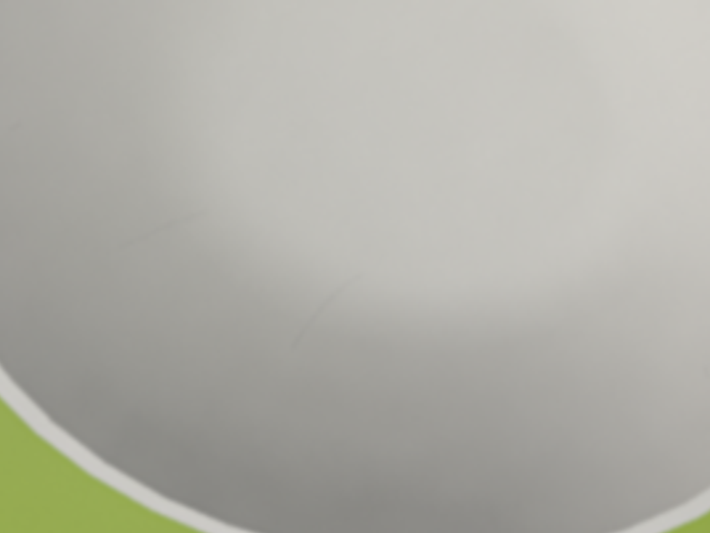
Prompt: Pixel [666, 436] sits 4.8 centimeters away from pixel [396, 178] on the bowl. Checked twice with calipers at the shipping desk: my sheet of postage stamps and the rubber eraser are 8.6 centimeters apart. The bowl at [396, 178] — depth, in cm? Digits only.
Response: 19

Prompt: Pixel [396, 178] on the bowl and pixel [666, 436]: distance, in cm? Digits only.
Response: 4.8

